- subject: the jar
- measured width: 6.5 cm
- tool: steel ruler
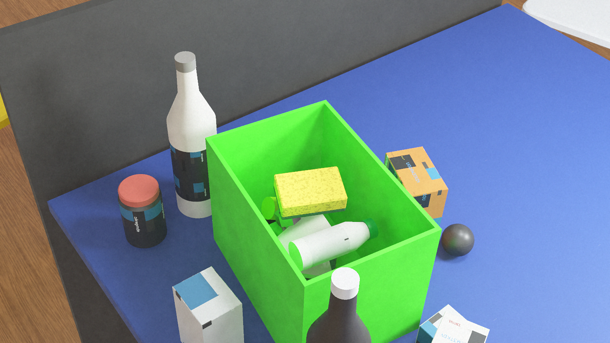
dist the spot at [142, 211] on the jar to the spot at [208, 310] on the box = 24.2 cm
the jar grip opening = 6.5 cm
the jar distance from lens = 110.3 cm
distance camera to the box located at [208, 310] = 93.1 cm
